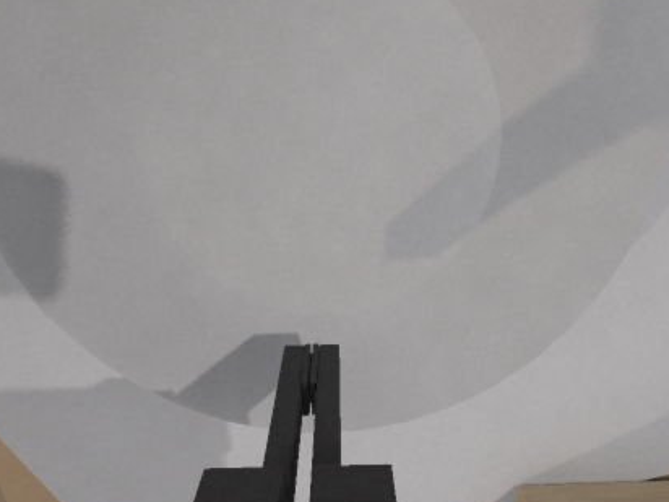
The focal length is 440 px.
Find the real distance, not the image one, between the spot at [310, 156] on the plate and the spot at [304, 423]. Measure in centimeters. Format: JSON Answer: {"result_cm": 10}
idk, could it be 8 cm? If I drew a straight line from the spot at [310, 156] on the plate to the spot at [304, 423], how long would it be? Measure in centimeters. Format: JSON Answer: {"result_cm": 10}
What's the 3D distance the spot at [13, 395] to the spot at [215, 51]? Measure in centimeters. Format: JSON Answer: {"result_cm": 16.4}
